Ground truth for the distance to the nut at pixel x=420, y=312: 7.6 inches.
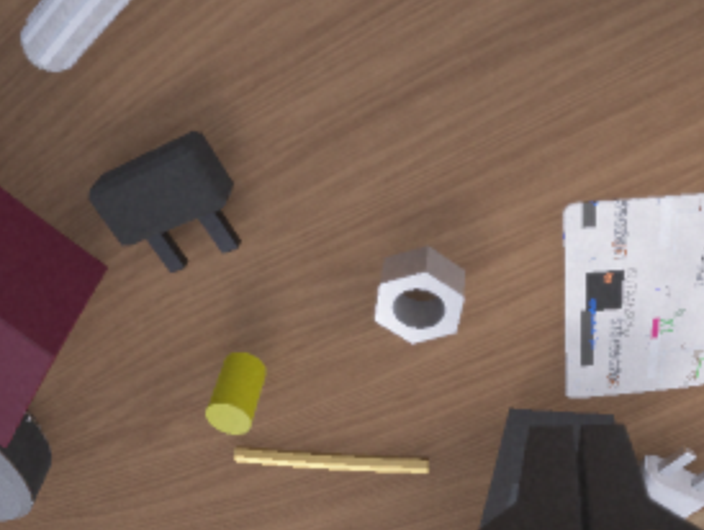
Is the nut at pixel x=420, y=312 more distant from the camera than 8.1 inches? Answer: No.
